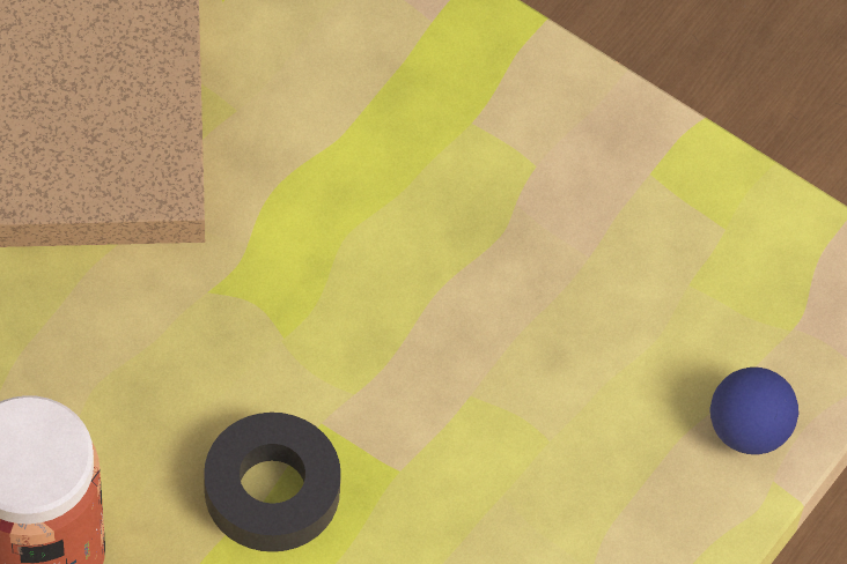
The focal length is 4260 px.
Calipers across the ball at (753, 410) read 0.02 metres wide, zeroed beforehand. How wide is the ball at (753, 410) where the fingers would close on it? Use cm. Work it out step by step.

True span ≈ 2.0 cm, as given
So the width is 2.0 cm.
